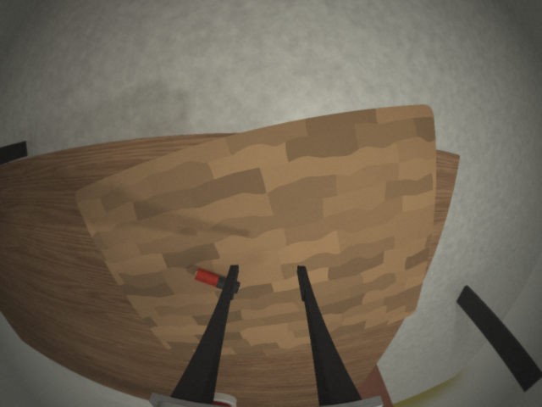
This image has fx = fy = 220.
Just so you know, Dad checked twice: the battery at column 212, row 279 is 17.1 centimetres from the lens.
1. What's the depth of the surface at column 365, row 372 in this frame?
27.2 centimetres.
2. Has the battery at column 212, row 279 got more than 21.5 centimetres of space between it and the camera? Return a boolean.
False
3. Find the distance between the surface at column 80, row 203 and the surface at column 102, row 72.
83.5 centimetres.
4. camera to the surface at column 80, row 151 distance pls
13.6 centimetres.
